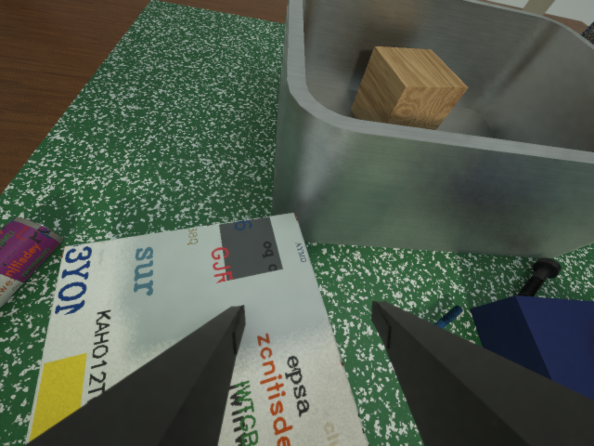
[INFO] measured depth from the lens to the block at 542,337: 101 millimeters
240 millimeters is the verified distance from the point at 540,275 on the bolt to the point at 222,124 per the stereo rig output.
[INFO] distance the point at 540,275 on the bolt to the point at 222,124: 240 millimeters
